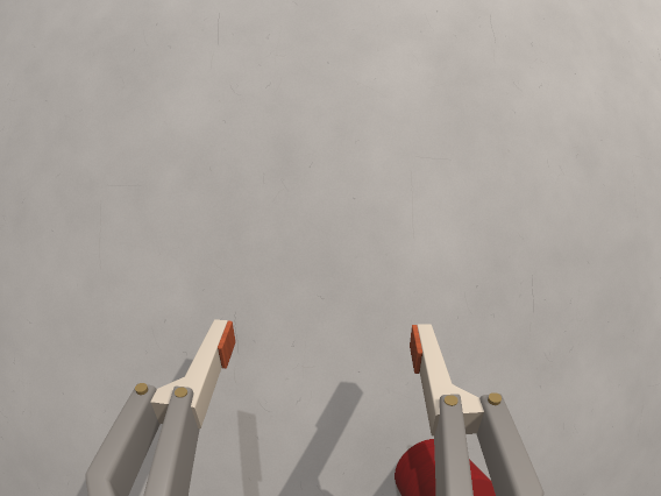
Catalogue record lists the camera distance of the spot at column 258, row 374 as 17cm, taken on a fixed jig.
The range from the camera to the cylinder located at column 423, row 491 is 14.2cm.
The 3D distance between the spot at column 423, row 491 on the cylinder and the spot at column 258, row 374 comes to 8.1cm.
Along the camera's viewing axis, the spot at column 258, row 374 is 17cm out.
